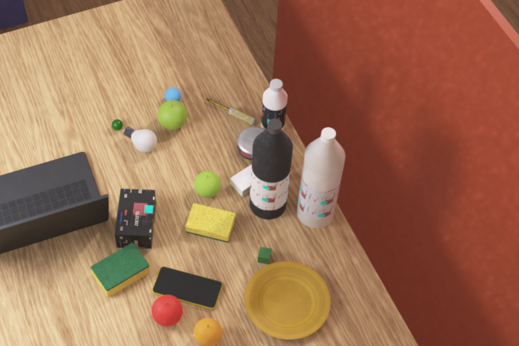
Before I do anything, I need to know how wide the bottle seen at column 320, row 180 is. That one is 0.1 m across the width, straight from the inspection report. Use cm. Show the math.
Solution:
True size = 10.0 cm, as given
Answer: 10.0 cm
